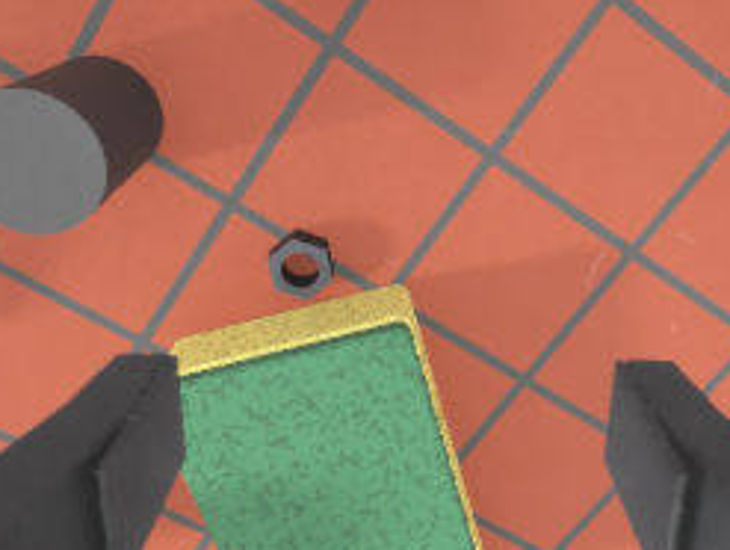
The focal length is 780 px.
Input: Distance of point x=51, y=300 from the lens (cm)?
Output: 22.7
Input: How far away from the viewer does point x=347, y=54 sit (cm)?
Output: 19.8
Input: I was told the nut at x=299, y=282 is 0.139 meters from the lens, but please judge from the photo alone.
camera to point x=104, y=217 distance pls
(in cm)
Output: 21.7
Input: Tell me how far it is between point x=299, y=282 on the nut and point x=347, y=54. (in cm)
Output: 6.3
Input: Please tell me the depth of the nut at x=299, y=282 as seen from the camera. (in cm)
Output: 21.8
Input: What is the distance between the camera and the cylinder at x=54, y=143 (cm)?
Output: 16.2
